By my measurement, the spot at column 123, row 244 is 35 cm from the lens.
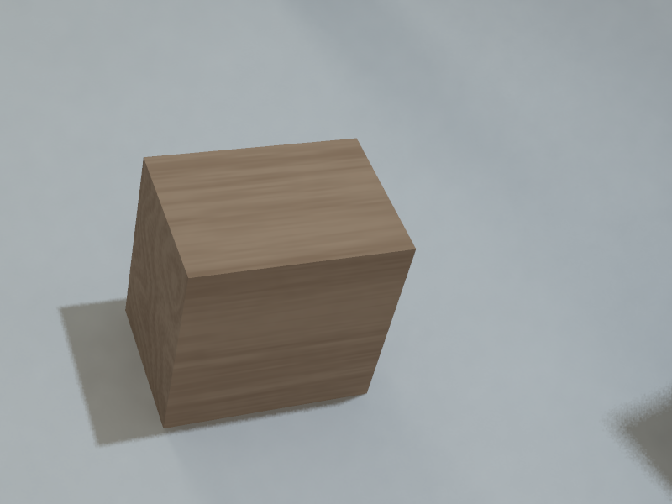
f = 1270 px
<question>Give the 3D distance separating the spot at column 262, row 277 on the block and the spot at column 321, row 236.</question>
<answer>About 1.8 cm.</answer>
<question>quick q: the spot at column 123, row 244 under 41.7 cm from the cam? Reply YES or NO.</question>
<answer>YES.</answer>
